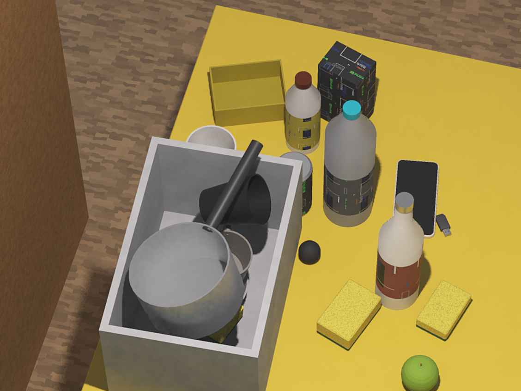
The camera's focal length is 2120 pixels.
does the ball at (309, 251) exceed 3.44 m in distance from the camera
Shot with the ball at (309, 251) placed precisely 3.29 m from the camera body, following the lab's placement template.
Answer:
no
